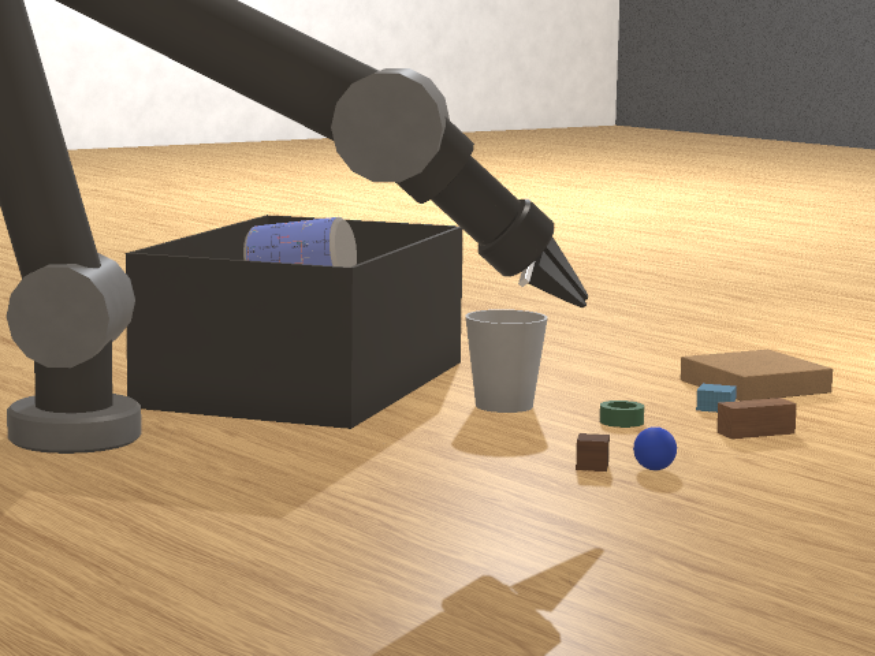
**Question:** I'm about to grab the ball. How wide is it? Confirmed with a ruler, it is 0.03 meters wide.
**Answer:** The stated value is 0.03 meters.

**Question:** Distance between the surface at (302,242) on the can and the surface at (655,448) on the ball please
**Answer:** It comes to 0.37 meters.

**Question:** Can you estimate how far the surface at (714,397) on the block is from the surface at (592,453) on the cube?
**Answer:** Straight line: 0.23 meters.

